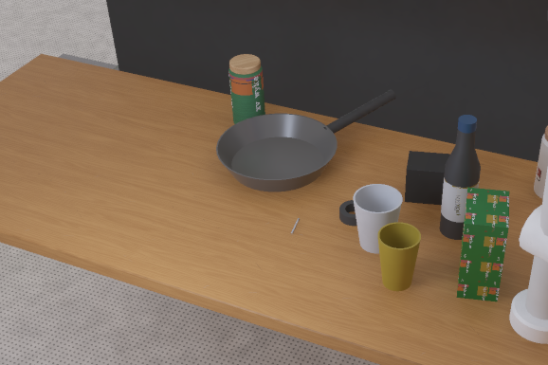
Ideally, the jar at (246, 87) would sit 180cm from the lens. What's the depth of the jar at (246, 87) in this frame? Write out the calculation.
True span ≈ 12.8 cm
Opposite edges: (244, 54), (249, 116)
Span in pixels = √((249 - 244)² + (116 - 54)²) = 62 px
Focal length ≈ 860 px
Depth = focal length × true span / span in pixels = 860 × 12.8 / 62 = 177.5 cm
